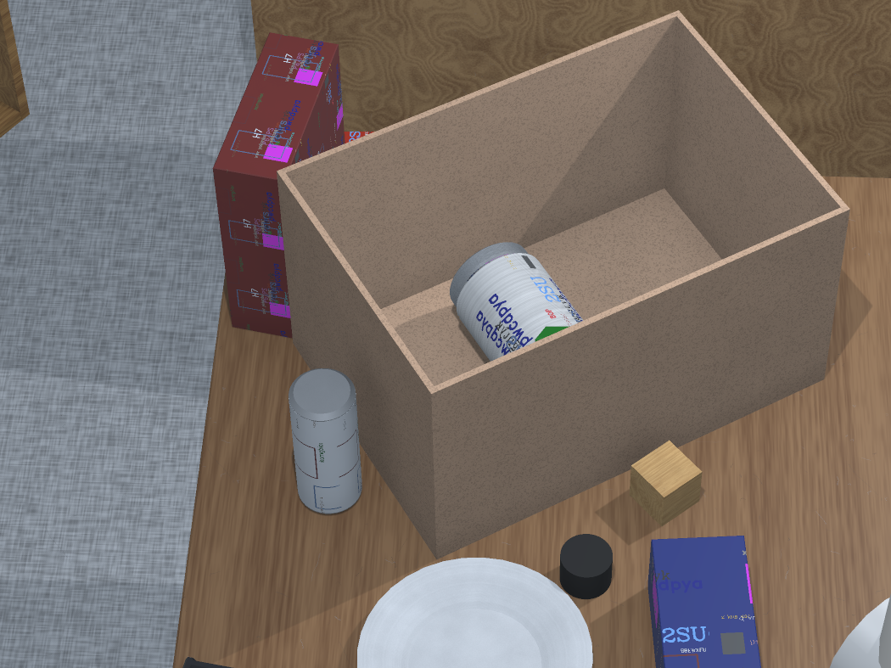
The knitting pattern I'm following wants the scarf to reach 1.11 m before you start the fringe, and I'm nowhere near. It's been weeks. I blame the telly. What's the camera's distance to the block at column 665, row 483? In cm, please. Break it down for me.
True size ~ 5.6 cm
Endpoints: (641, 506), (689, 459)
Apparent size = sqrt((689 - 641)**2 + (506 - 459)**2) = 67 px
Focal length ~ 2670 px
Distance from the camera = focal length * true size / apparent size = 2670 * 5.6 / 67 = 223.2 cm
